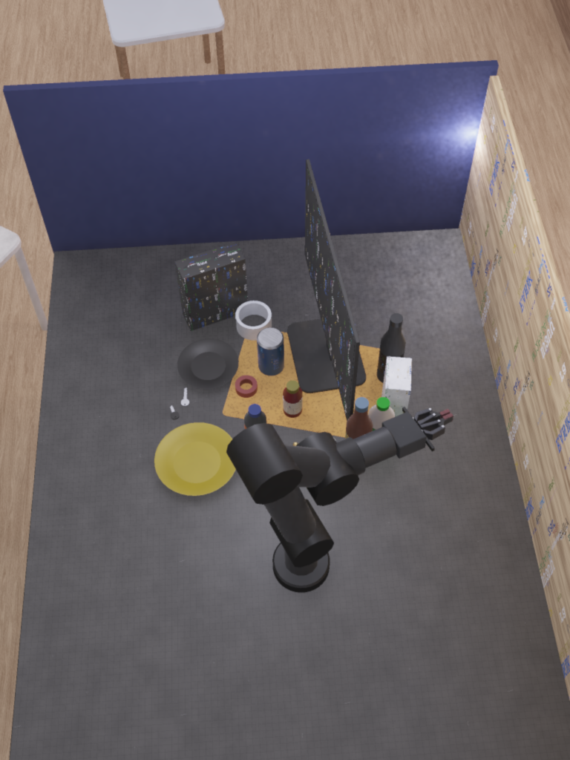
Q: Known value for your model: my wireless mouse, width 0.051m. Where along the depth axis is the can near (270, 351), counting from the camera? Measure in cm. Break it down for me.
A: Physical span ≈ 6.3 cm
Endpoints: (257, 351), (283, 351)
Apparent span = 283 - 257 = 26 px
Focal length ≈ 950 px
Distance from the camera = focal length · physical span / apparent span = 950 · 6.3 / 26 = 230.2 cm
